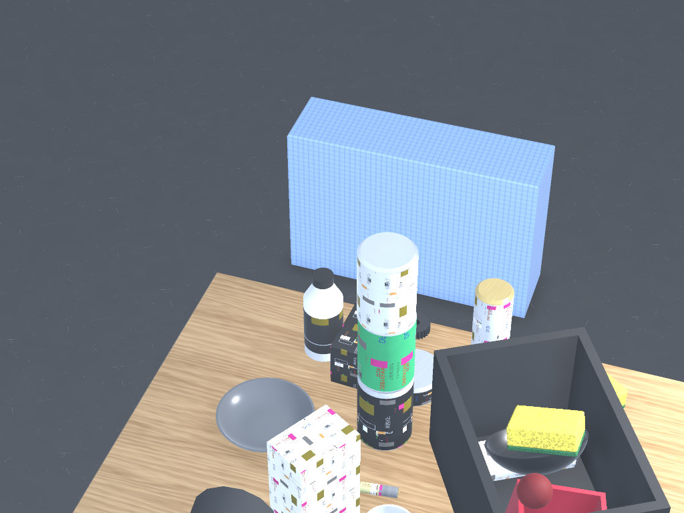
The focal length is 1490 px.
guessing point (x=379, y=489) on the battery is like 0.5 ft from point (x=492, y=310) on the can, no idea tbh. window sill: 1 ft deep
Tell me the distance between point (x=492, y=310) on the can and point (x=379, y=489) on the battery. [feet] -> 1 ft.
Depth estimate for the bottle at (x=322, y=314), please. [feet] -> 6.7 ft.
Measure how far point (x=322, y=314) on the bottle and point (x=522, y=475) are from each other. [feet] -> 1.2 ft.
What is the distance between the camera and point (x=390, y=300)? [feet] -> 5.9 ft.
